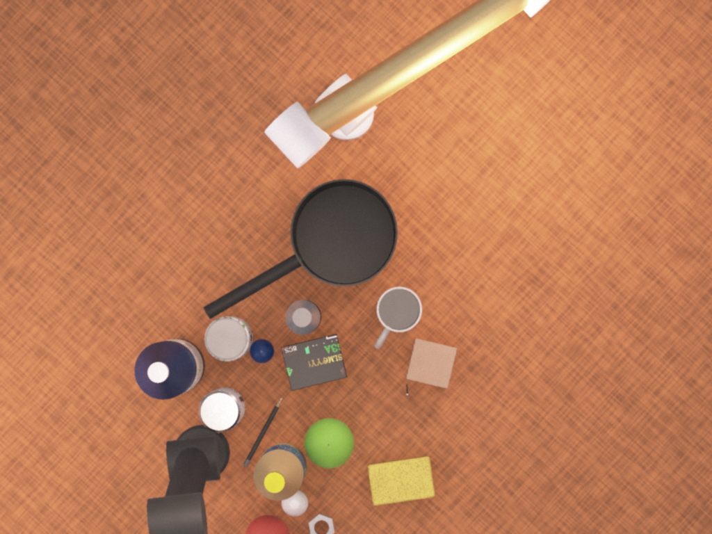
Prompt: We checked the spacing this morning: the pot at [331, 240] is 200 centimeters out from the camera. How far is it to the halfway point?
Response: 100 centimeters

